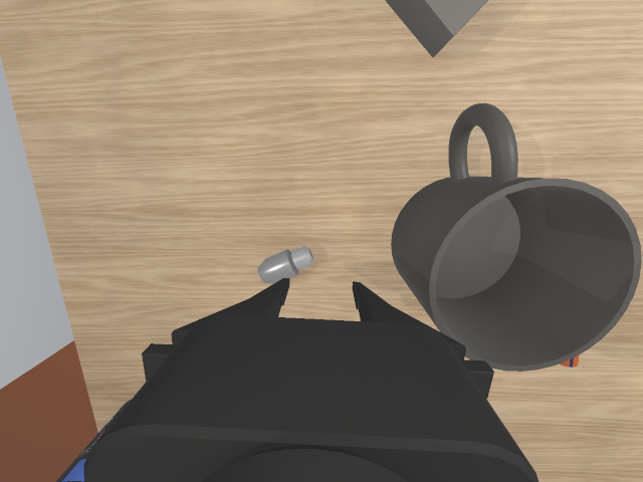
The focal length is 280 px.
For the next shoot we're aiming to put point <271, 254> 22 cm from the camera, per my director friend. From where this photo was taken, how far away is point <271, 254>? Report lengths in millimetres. 204 millimeters.
